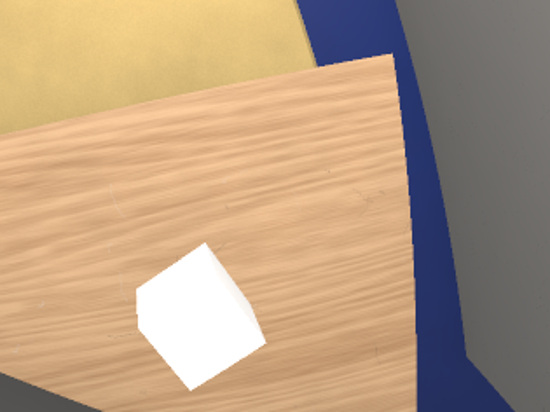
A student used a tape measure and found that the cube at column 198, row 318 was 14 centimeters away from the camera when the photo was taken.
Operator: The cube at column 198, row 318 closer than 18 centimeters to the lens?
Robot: yes
